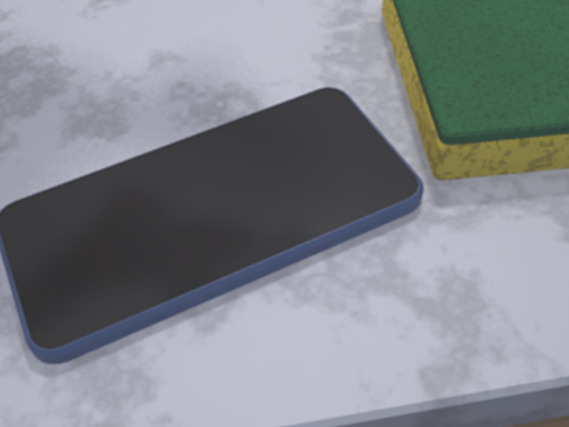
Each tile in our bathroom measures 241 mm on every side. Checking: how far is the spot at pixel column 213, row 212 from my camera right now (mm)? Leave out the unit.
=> 242
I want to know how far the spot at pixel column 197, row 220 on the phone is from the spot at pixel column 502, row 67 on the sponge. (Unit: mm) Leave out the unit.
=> 128
